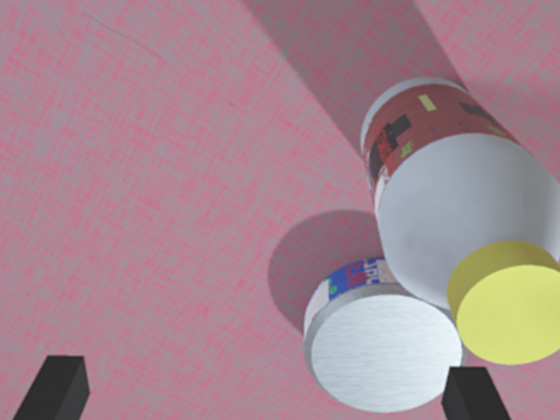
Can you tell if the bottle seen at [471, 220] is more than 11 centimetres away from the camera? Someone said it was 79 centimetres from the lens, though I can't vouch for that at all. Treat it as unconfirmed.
yes
